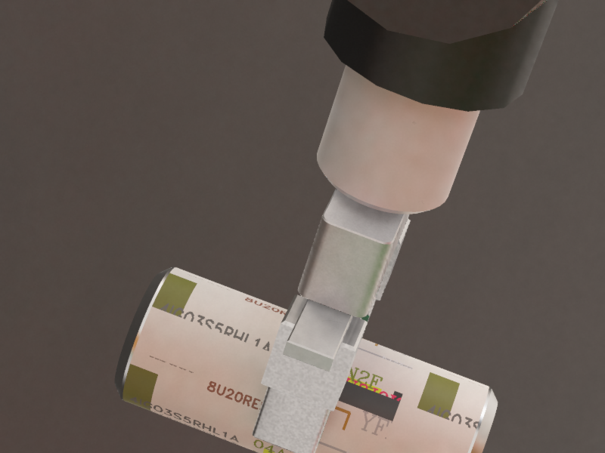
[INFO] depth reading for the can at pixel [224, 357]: 672 mm.
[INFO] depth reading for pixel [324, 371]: 631 mm.
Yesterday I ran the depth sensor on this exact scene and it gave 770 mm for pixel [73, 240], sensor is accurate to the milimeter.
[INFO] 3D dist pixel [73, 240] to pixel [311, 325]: 180 mm.
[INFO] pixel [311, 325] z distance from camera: 621 mm.
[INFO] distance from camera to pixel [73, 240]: 770 mm.
